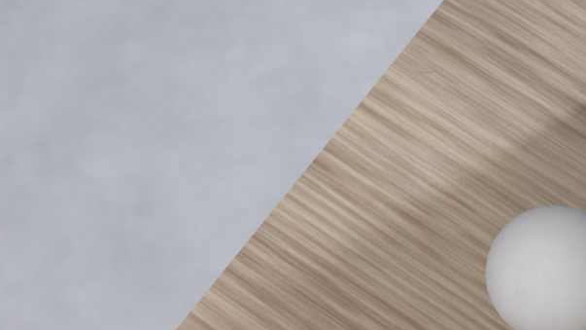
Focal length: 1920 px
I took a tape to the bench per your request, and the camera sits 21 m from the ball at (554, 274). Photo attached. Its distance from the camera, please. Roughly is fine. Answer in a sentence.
About 21 inches, going by the photo. Is 21 m a typo?

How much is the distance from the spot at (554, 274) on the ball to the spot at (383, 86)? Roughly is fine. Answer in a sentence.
I get 4 inches.

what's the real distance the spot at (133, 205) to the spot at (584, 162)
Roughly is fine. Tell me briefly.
Somewhere around 39 inches.

